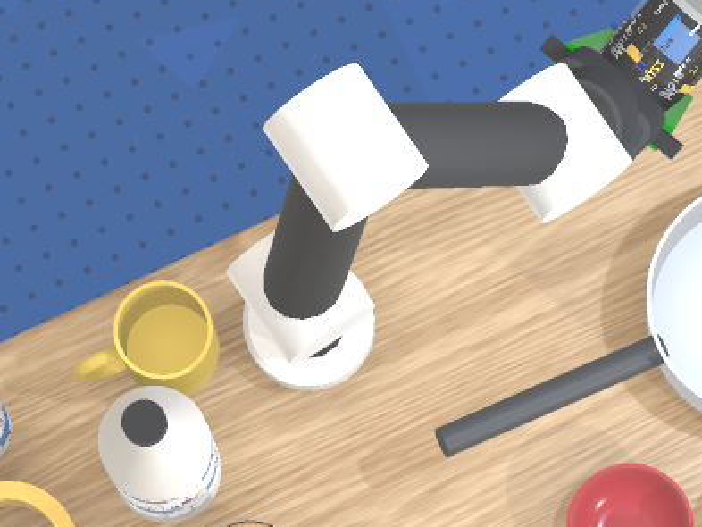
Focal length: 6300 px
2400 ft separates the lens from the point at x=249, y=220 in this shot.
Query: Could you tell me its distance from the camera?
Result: Roughly 16.9 ft. The 2400 ft figure must have the wrong number or unit.
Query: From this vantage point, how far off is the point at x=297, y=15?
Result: Approximately 17 ft
